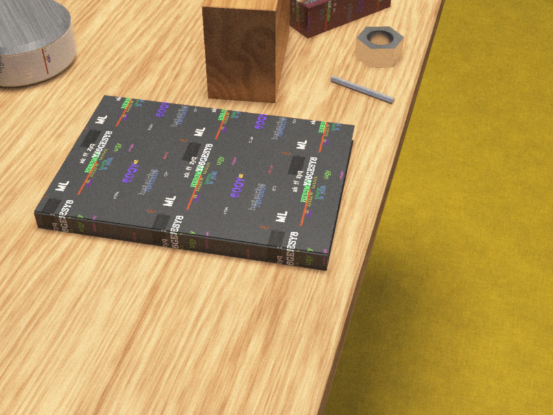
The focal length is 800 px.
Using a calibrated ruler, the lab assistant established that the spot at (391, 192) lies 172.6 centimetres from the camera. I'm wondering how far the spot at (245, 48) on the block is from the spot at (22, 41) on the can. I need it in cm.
16.5
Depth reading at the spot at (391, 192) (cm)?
172.6
